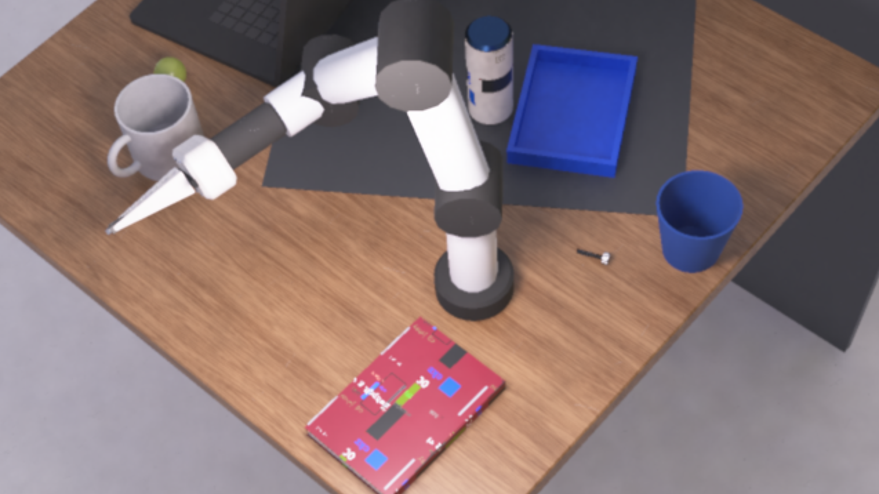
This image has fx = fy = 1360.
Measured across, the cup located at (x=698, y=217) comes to 0.08 metres.
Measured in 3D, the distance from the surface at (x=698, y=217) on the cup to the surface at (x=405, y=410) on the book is 0.4 metres.
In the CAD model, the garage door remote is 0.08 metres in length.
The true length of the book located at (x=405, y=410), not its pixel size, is 0.18 metres.
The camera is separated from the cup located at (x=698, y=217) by 1.51 metres.
